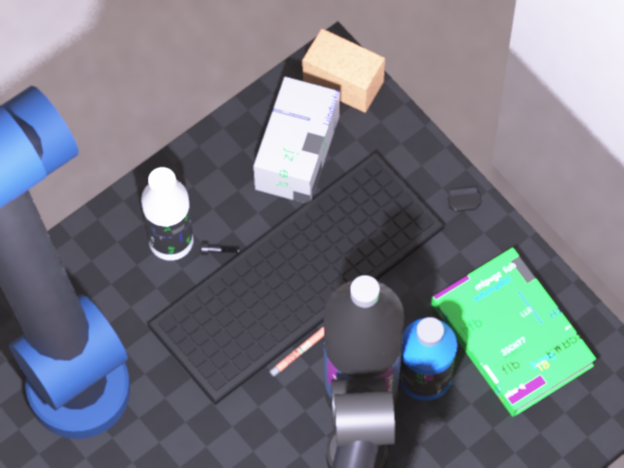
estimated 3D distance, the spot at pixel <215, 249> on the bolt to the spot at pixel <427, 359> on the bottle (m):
0.33
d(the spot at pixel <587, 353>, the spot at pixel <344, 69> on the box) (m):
0.46
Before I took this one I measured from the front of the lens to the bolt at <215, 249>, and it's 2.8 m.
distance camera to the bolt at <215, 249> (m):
2.8
